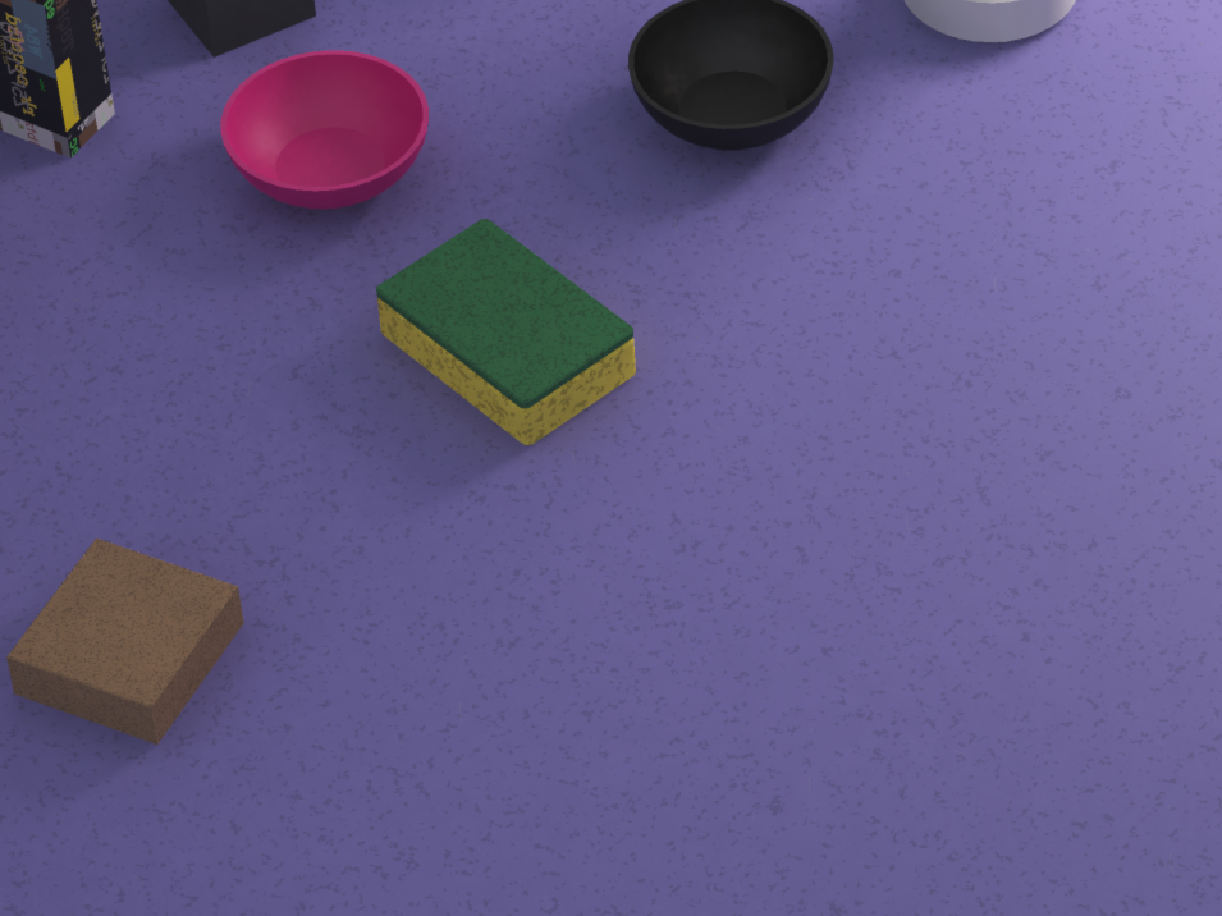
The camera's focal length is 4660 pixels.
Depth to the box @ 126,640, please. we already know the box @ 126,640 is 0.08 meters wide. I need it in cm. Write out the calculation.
True size = 8.0 cm (as stated)
Endpoints: (42, 610), (210, 670)
Size in pixels = sqrt((210 - 42)**2 + (670 - 610)**2) = 178 px
Distance from the camera = focal length * true size / size in pixels = 4660 * 8.0 / 178 = 209.4 cm
